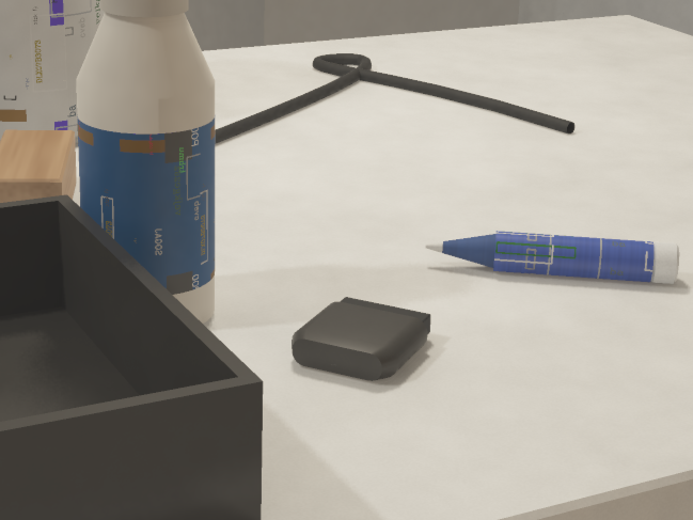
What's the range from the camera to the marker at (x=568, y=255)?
60.1 cm

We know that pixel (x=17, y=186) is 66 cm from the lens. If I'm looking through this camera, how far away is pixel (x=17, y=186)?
66 cm

